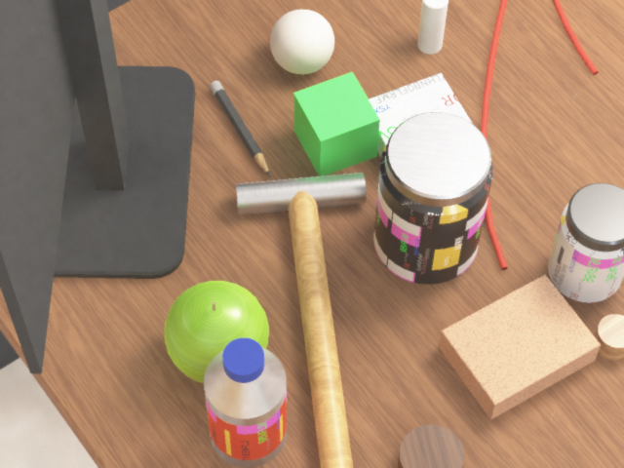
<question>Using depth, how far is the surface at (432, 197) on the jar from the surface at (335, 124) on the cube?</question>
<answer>16.2 cm</answer>
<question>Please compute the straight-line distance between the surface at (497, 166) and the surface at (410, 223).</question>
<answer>17.5 cm</answer>
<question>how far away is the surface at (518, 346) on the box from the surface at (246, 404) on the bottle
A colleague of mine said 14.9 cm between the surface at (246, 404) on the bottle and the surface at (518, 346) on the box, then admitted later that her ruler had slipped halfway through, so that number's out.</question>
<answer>24.1 cm</answer>
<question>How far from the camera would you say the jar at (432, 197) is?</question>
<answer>112.2 cm</answer>
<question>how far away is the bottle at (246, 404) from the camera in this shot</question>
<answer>106.4 cm</answer>
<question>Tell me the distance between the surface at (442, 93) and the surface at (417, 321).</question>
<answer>21.7 cm</answer>
